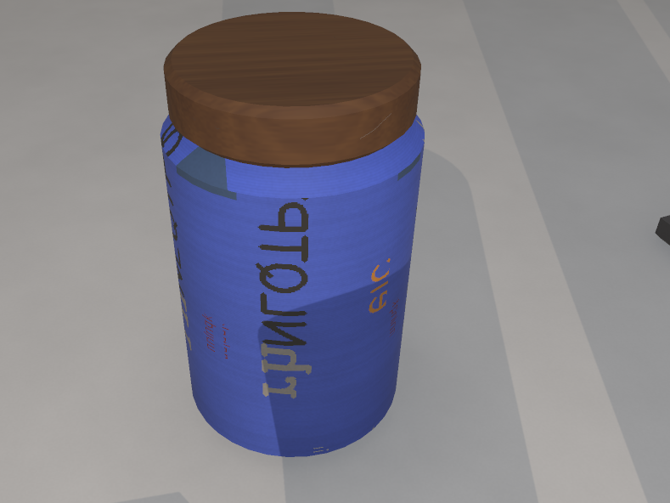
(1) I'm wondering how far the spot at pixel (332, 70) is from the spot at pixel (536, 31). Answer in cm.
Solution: 39.4
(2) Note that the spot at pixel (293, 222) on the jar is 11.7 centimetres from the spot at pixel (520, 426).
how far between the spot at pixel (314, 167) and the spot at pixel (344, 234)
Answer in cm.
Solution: 1.8
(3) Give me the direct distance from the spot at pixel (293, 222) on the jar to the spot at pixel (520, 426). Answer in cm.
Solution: 11.7
